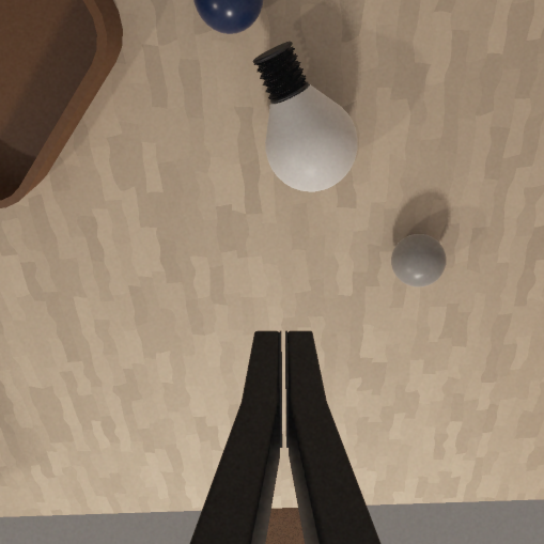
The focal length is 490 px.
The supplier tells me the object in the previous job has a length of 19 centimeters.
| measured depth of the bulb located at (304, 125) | 28.6 centimeters |
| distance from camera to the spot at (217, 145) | 34.5 centimeters |
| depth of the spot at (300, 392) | 11.8 centimeters |
